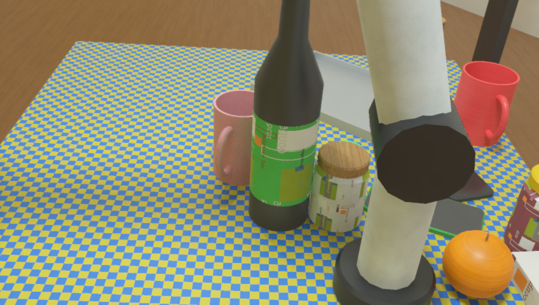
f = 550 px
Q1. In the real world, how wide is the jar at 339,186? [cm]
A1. 6.3

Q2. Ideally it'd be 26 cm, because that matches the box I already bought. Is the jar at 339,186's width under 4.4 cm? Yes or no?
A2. no

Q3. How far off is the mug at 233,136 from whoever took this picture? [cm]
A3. 70.4

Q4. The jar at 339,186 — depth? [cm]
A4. 63.2

